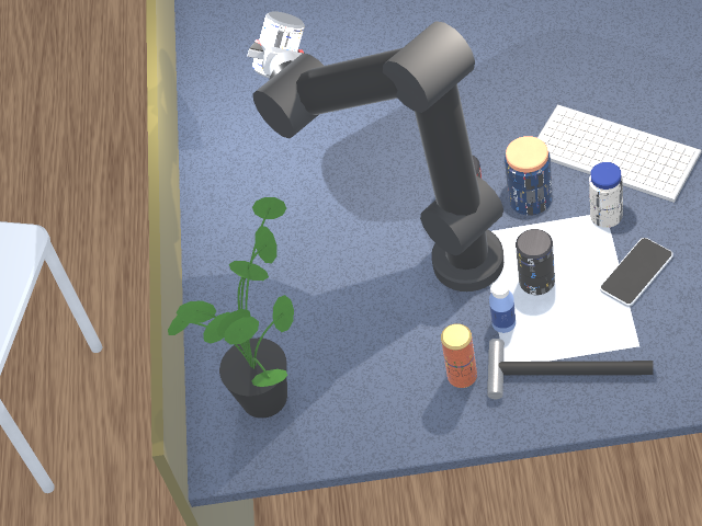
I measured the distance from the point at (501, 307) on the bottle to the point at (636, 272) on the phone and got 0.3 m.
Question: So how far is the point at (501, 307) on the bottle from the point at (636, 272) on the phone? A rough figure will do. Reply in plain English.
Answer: It's 0.3 m.

